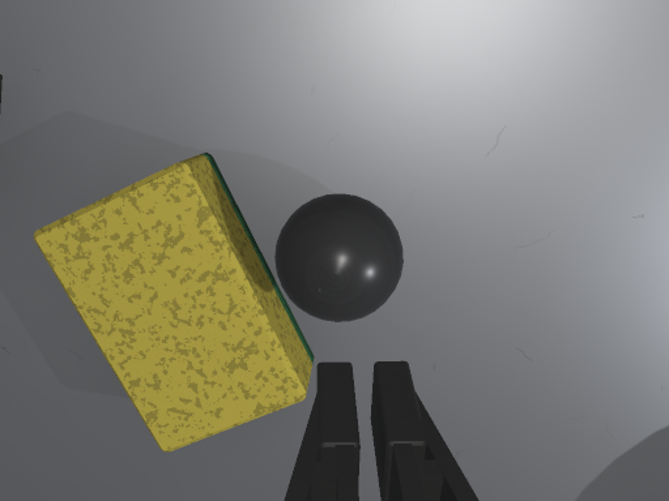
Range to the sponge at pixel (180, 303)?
202 millimetres
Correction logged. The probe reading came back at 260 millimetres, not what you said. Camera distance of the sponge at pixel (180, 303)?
260 millimetres
